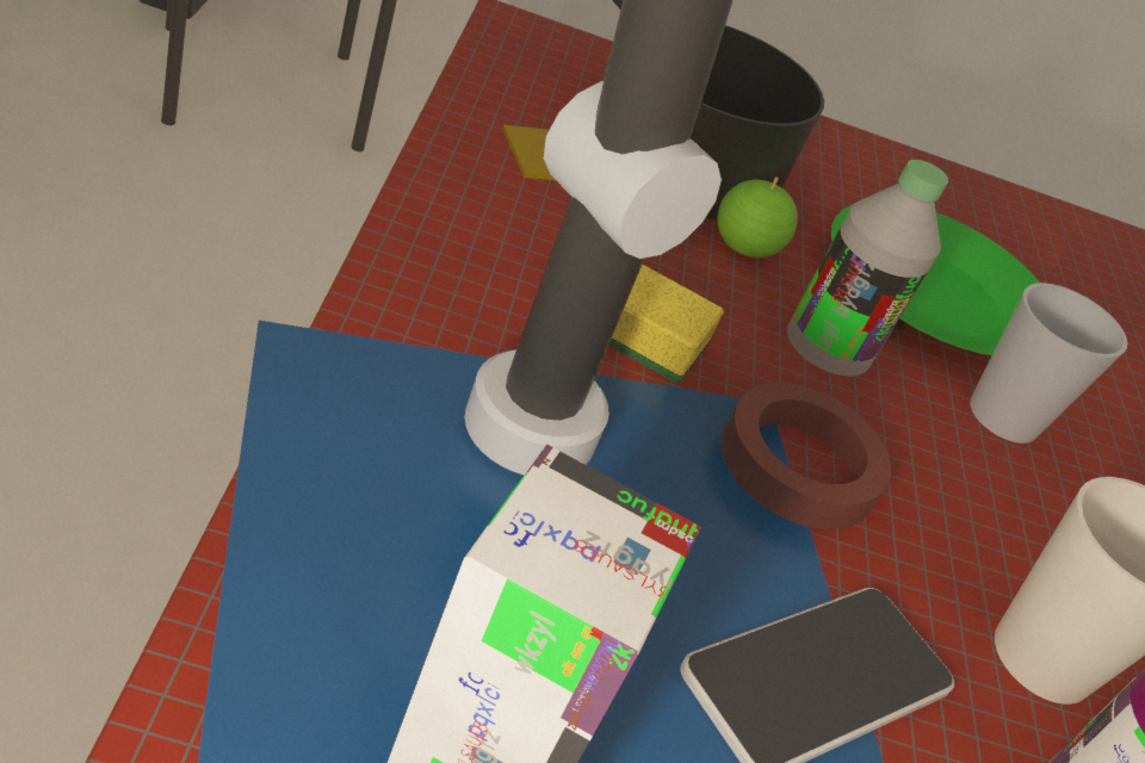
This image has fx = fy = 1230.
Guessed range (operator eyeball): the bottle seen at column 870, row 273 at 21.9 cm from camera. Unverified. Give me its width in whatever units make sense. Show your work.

Depth ≈ 85.9 cm
Endpoints: (833, 240), (916, 290)
Apparent size = √((916 − 833)² + (290 − 240)²) = 97 px
True size = depth × apparent size / focal length = 85.9 × 97 / 1230 = 6.8 cm
